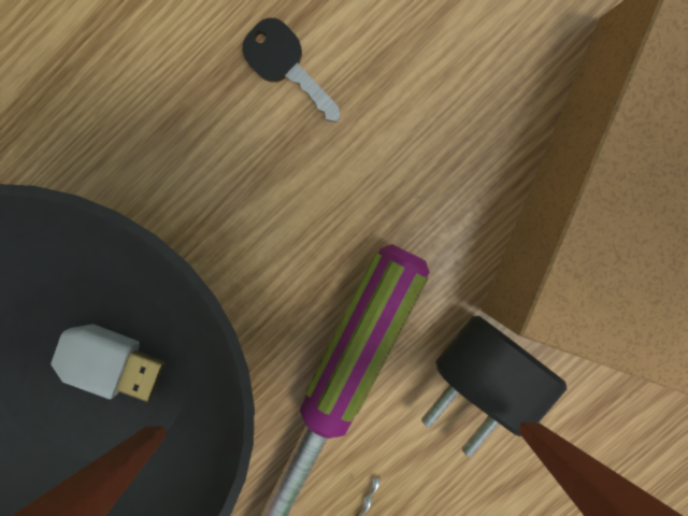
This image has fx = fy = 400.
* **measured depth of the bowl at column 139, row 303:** 14 cm
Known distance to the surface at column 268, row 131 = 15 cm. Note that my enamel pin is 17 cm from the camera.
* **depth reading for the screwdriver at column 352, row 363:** 14 cm
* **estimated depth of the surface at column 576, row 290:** 12 cm
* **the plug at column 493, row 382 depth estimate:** 14 cm
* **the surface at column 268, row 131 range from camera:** 15 cm
